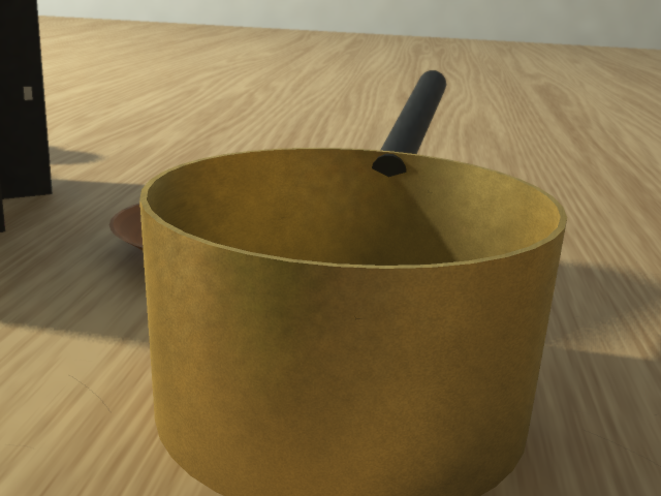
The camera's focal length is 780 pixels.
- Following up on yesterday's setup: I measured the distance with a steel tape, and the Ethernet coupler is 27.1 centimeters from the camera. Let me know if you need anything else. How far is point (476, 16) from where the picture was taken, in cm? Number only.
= 278.1
